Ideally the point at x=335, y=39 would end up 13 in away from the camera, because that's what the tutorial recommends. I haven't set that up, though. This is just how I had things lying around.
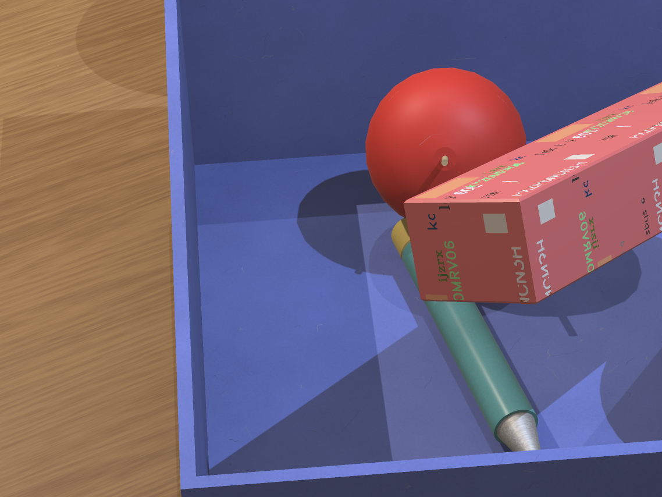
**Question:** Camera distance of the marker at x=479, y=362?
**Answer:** about 30.2 in

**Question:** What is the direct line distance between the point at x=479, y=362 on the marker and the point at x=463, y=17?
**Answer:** about 6.3 in

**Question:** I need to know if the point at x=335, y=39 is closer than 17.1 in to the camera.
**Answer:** nope

